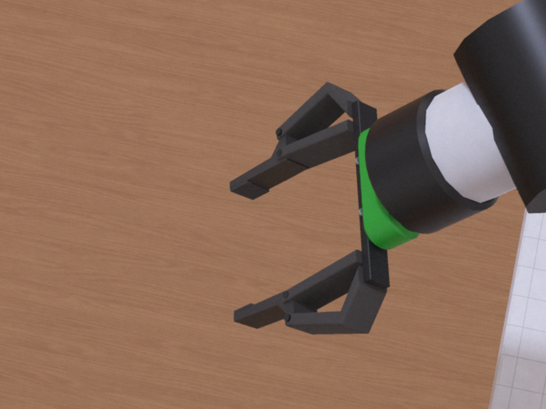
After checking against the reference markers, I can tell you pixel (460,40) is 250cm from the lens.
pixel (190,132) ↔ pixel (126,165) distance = 10cm
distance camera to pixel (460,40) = 250cm
